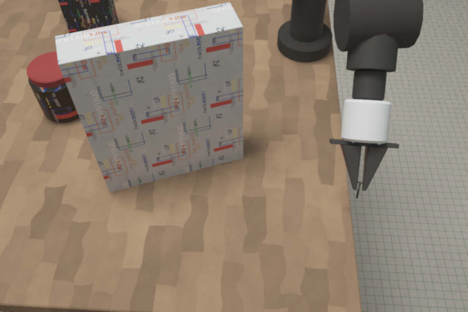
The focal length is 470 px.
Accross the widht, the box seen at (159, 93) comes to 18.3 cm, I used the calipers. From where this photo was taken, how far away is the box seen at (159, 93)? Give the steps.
Real span ≈ 18.3 cm (given)
Opposite edges: (78, 115), (243, 83)
Span in pixels = √((243 - 78)² + (115 - 83)²) = 168 px
Distance from the camera = focal length · real span / span in pixels = 470 · 18.3 / 168 = 51.2 cm
